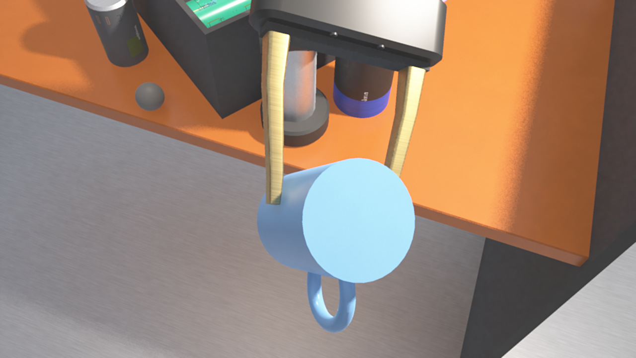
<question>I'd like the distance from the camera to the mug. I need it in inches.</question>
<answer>12.2 inches</answer>
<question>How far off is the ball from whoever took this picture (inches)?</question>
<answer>31.9 inches</answer>
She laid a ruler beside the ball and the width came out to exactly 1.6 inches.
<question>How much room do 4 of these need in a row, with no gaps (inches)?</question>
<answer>6.4 inches</answer>
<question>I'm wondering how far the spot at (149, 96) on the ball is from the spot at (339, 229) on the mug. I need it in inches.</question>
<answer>22.8 inches</answer>
